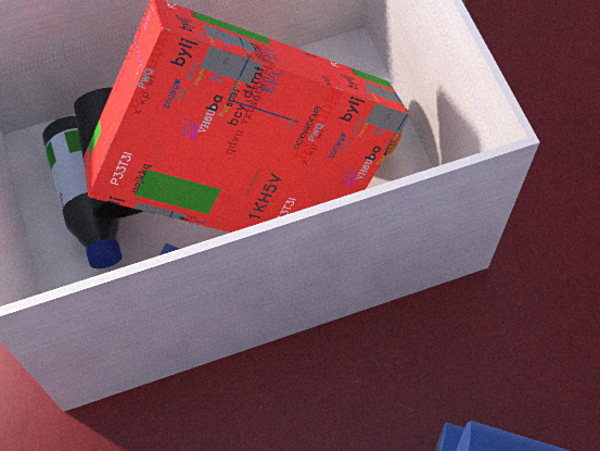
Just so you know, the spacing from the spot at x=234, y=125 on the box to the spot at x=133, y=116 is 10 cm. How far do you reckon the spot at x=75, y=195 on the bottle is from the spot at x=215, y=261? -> roughly 30.6 cm
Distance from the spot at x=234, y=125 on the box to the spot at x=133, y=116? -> 10 cm
